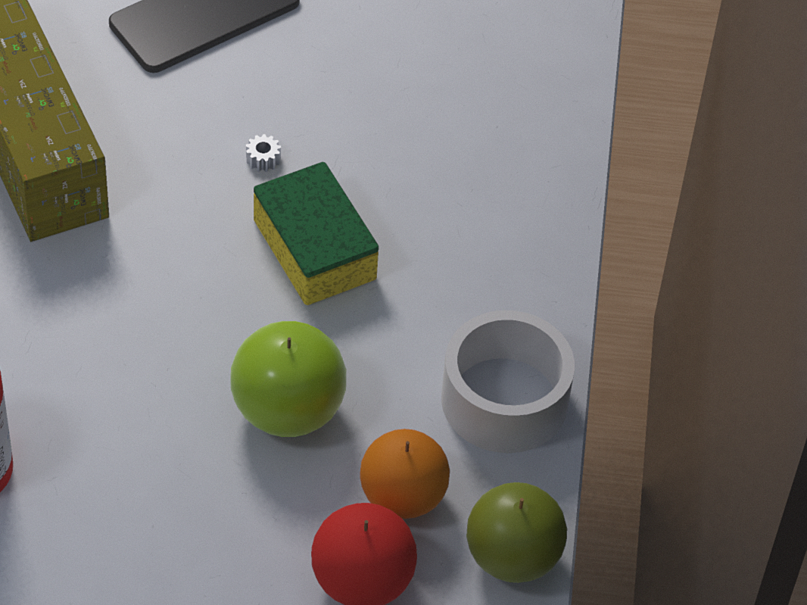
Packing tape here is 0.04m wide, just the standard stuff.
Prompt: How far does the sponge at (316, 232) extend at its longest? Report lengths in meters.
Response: 0.1

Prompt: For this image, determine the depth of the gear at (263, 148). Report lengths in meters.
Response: 1.97

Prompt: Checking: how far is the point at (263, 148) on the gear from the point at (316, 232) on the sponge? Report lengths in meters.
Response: 0.13

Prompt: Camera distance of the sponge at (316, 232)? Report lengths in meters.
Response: 1.88

